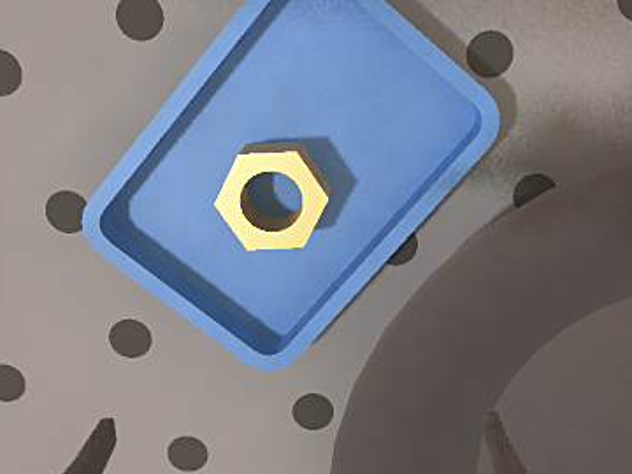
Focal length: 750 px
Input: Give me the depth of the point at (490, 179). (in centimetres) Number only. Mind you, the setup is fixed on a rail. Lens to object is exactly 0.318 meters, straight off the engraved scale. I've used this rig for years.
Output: 31.8
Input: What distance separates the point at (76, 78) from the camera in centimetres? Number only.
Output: 31.4
